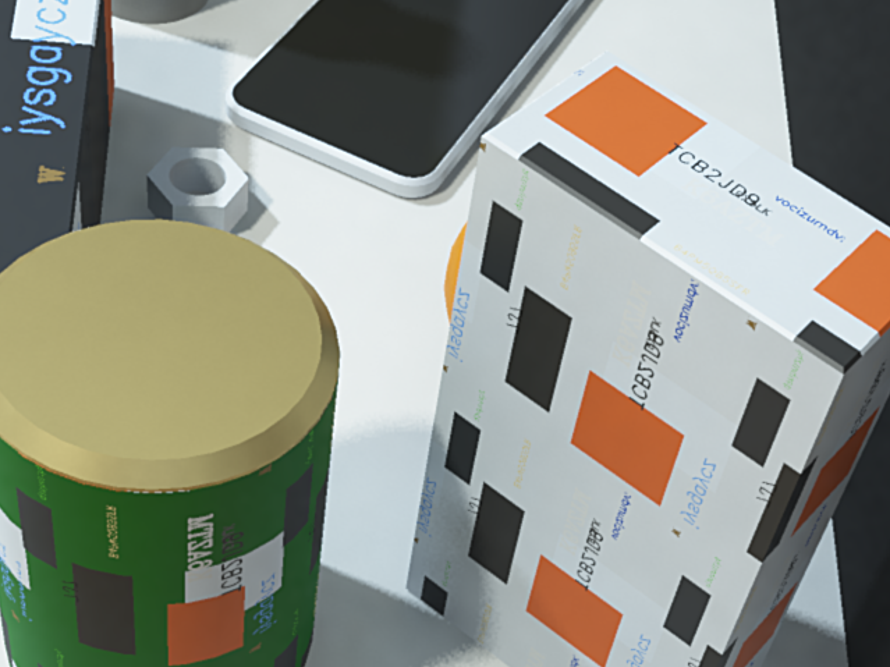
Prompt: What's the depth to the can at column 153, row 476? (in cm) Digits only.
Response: 32.6

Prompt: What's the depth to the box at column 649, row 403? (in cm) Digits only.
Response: 34.9

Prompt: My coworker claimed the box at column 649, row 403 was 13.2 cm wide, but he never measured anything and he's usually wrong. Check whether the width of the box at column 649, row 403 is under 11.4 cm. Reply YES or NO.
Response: YES

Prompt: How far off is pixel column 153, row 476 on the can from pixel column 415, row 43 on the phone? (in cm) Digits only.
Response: 29.5

